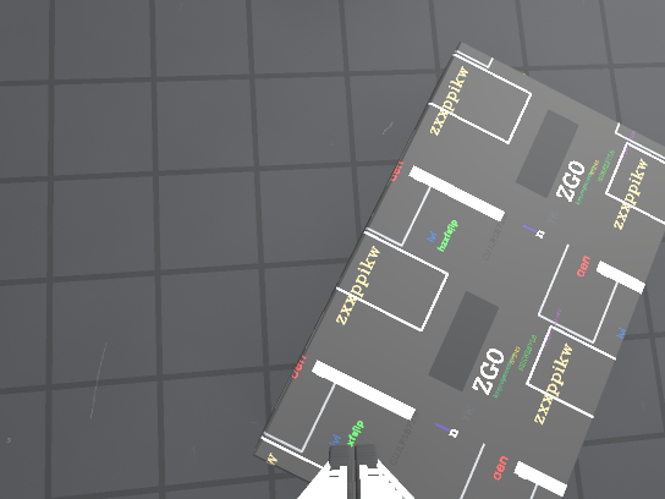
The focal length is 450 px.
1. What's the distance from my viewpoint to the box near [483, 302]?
I'd say 6 inches.
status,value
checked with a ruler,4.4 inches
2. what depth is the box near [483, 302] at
Depth: 4.4 inches.
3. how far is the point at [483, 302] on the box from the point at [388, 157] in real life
It comes to 2.2 inches.
